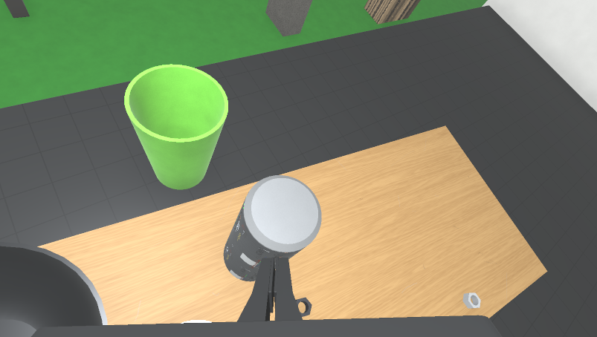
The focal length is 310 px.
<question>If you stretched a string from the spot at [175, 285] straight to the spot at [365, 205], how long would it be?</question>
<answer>approximately 228 millimeters</answer>
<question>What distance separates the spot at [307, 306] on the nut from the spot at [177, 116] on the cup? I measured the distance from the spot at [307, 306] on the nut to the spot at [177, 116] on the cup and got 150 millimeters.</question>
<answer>150 millimeters</answer>
